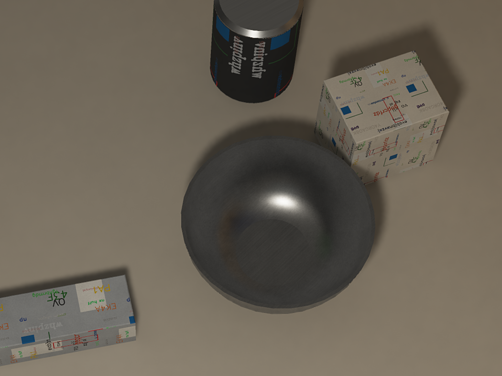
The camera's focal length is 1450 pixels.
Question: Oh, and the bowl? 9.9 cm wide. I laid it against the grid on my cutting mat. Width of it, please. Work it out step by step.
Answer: Physical span = 9.9 cm (your figure)
There's nothing to calculate: the width is 9.9 cm.
